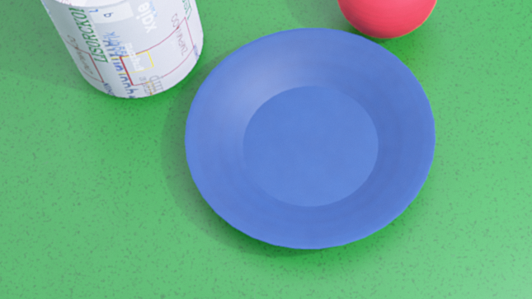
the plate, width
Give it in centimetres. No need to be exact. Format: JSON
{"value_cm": 15}

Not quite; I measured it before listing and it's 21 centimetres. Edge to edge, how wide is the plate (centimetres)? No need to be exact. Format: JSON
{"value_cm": 21}

